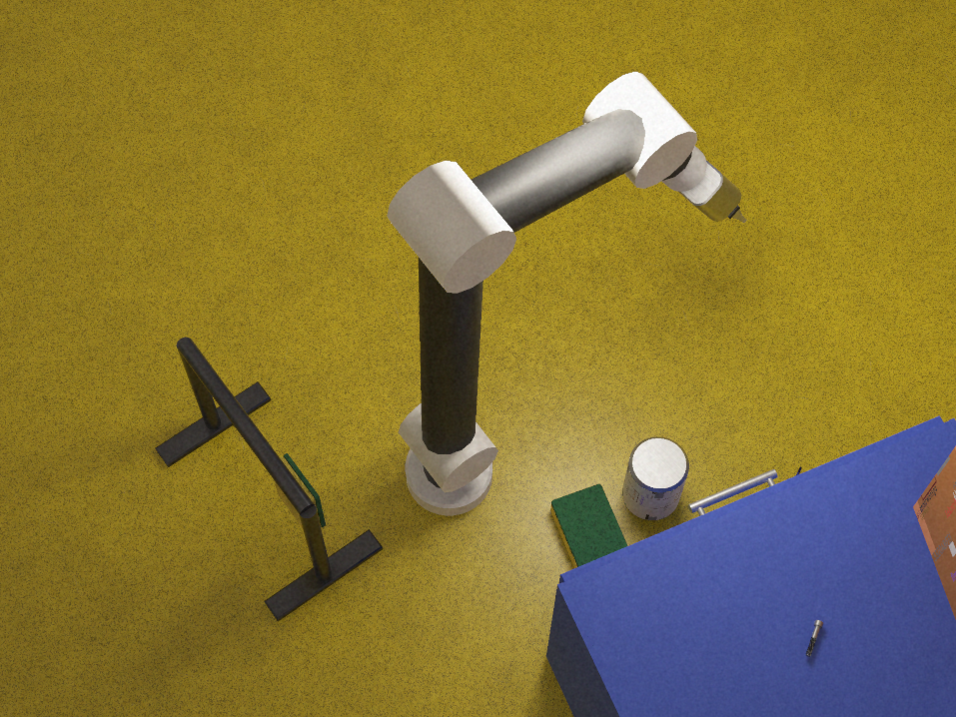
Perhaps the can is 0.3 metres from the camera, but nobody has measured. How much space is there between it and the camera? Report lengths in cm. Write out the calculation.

True size ≈ 7.0 cm
Edges: (627, 471), (683, 485)
Size in pixels = √((683 − 627)² + (485 − 471)²) = 58 px
Focal length ≈ 1700 px
Distance = focal length × true size ÷ size in pixels = 1700 × 7.0 ÷ 58 = 205.2 cm
